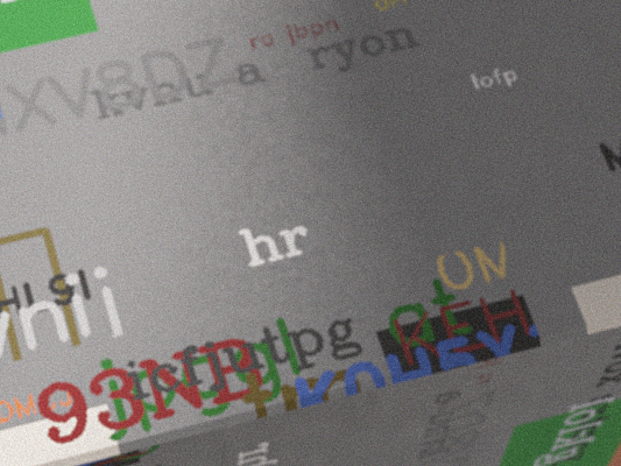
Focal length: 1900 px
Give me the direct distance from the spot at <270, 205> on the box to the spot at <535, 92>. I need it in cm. 3.3 centimetres
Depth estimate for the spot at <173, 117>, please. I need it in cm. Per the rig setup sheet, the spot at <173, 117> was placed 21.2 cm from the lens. 21.2 centimetres
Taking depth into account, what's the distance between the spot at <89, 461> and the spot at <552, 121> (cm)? 6.5 centimetres
